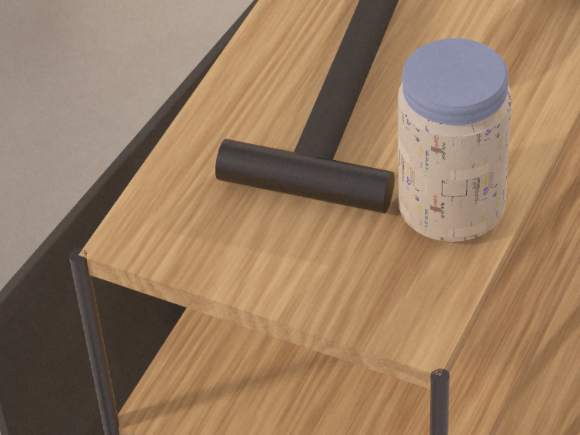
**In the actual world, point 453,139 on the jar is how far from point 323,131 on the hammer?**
~13.1 centimetres

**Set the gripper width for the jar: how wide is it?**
~6.5 centimetres

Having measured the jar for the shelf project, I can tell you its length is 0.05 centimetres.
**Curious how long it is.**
About 12.6 centimetres, going by the photo. Is 0.05 centimetres a typo?

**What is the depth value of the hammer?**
~125.4 centimetres

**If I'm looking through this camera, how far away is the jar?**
~115.1 centimetres

